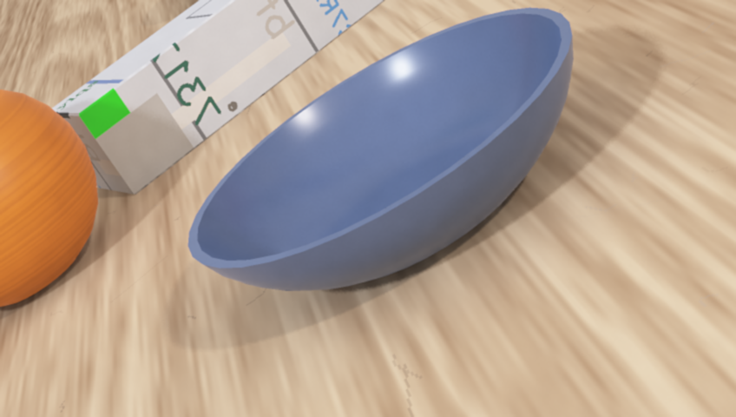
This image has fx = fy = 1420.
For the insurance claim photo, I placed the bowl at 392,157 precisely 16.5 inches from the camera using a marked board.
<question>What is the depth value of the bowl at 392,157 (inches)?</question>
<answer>16.5 inches</answer>
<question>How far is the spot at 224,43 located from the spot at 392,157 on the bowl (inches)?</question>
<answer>6.9 inches</answer>
